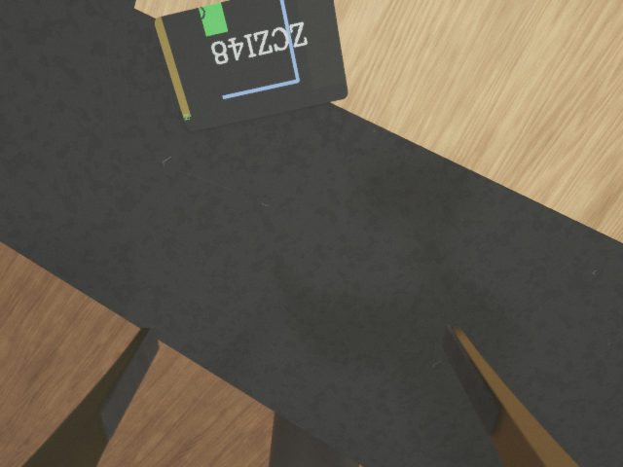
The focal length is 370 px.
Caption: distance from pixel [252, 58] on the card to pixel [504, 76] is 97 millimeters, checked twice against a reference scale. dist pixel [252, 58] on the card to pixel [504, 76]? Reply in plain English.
Straight line: 97 millimeters.
